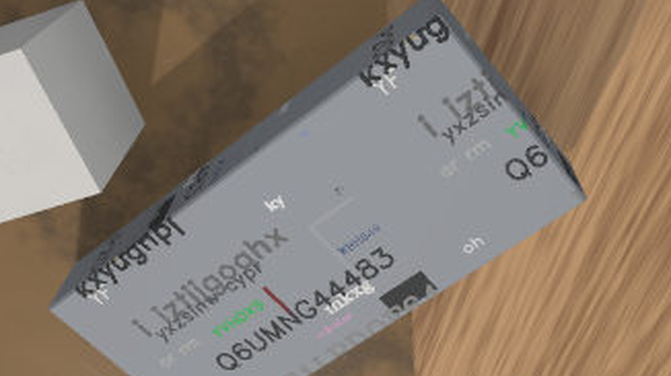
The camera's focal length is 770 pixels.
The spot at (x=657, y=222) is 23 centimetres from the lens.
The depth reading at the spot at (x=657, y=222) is 23 centimetres.
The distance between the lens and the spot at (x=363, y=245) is 21.1 centimetres.
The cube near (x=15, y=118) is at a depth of 17.9 centimetres.
